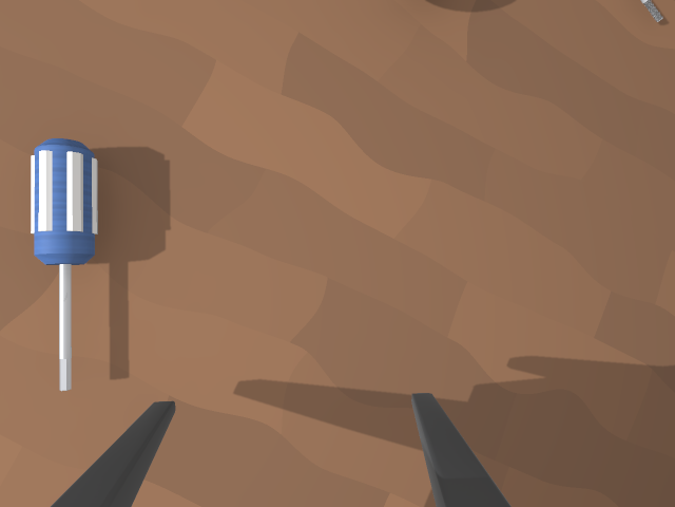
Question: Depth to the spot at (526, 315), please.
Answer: Looks like 19.5 centimeters.

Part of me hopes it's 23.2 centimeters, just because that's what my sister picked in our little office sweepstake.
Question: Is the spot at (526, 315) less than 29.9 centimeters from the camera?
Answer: Yes.

